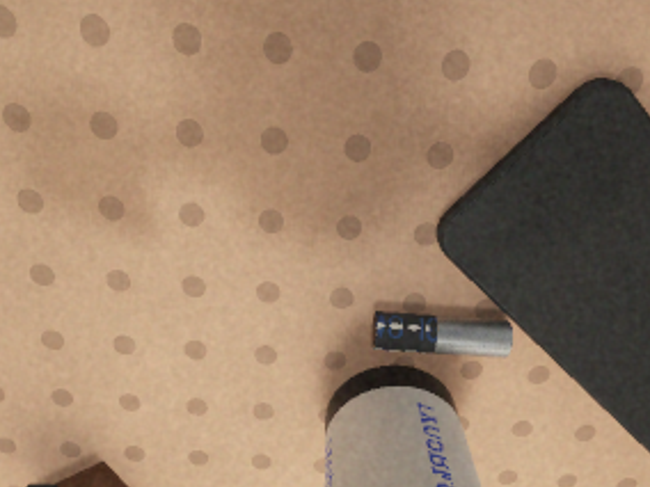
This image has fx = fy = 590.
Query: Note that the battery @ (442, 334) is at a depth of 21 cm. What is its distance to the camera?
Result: 21 cm
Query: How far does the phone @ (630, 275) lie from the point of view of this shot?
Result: approx. 20.7 cm
